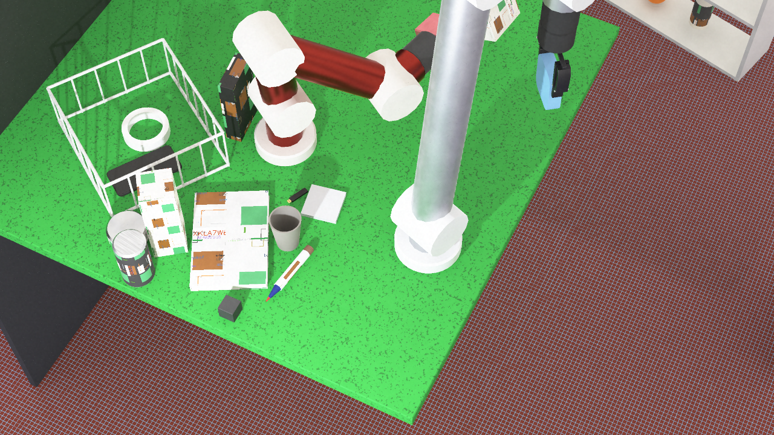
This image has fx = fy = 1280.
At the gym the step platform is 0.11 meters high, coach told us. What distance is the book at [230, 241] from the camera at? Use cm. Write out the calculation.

Real span: about 15.4 cm
Endpoints: (192, 240), (268, 241)
Span in the image = sqrt((268 - 192)^2 + (241 - 240)^2) = 76 px
Distance from the camera = focal length * real span / span in the image = 1280 * 15.4 / 76 = 259.4 cm
